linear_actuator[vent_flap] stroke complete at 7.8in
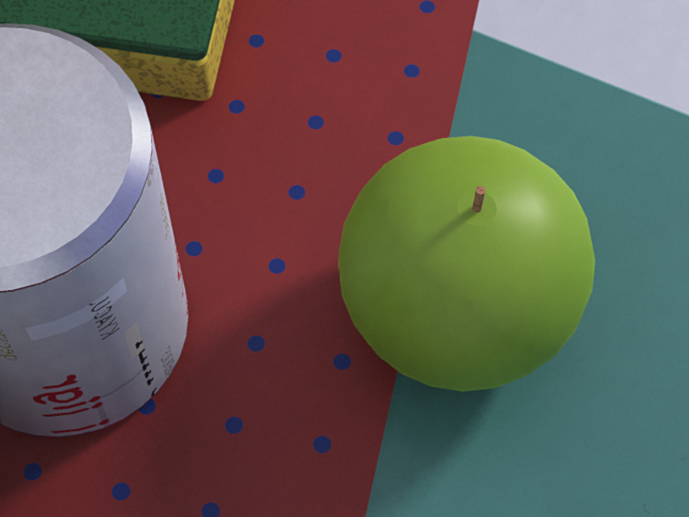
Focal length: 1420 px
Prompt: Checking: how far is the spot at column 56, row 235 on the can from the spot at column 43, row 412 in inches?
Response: My estimate is 3.4in.

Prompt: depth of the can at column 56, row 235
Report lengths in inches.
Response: That's 12.7in.

